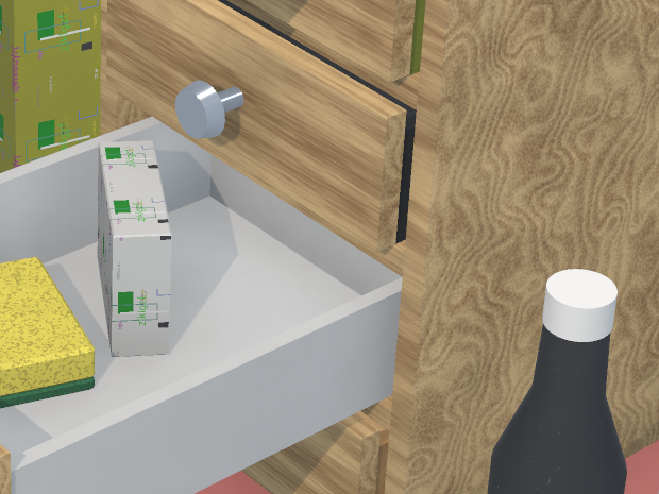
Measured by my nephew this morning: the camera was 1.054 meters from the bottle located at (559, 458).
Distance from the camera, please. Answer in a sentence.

Relative to the camera, the bottle located at (559, 458) sits at a depth of 1.054 meters.

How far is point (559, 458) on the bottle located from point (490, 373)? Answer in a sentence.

Taking depth into account, point (559, 458) on the bottle and point (490, 373) are 0.143 meters apart.

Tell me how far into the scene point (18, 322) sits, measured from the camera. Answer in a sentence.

In camera coordinates, point (18, 322) has a depth of 1.169 meters.

